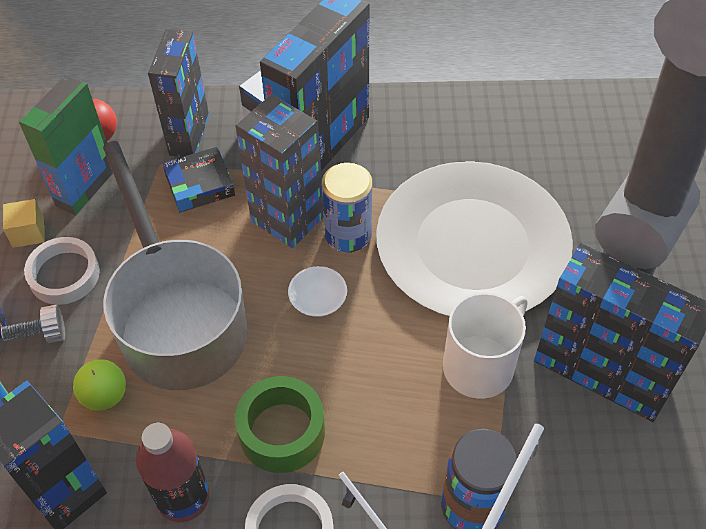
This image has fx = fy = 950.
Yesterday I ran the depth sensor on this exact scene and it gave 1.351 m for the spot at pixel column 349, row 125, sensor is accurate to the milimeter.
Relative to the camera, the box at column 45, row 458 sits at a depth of 0.94 m.
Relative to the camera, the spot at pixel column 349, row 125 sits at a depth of 1.351 m.
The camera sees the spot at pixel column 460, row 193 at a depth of 1.31 m.
